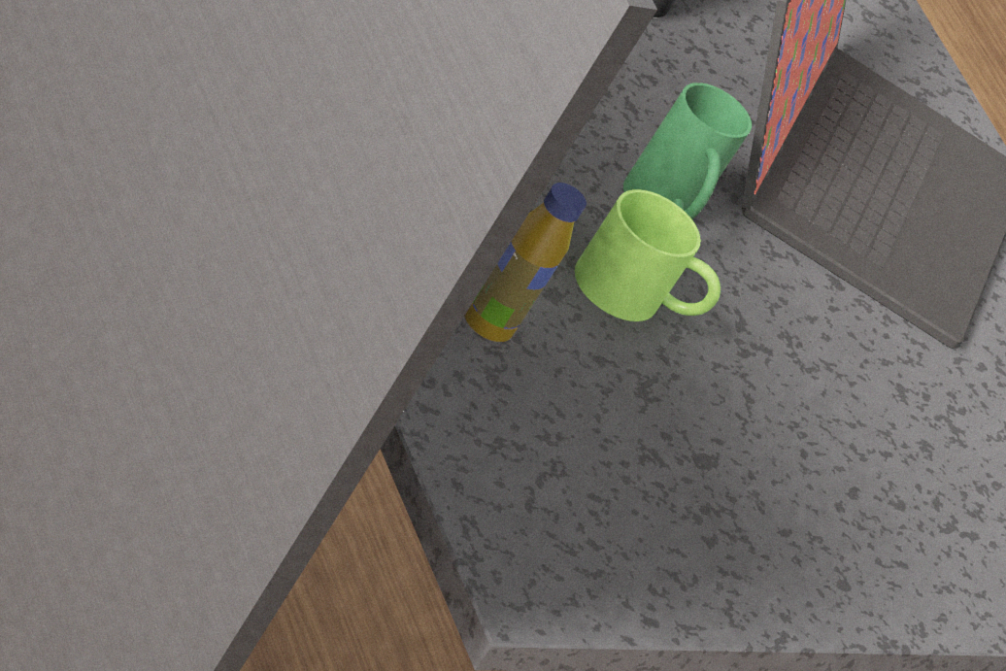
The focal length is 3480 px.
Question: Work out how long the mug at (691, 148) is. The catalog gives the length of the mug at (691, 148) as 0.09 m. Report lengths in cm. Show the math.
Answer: Actual size = 9.0 cm (given)
No estimate is needed, so the answer is 9.0 cm.
